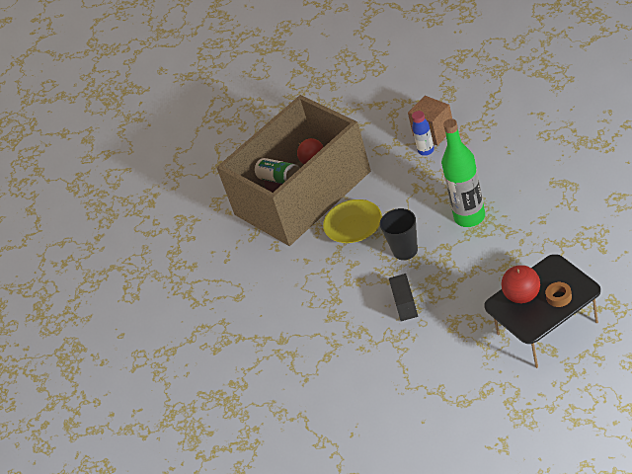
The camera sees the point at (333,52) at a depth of 3.9 metres.
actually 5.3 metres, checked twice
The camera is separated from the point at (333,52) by 5.3 metres.
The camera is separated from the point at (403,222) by 4.5 metres.
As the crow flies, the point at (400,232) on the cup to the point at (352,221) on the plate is 0.21 metres.
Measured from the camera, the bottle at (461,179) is 4.38 metres away.
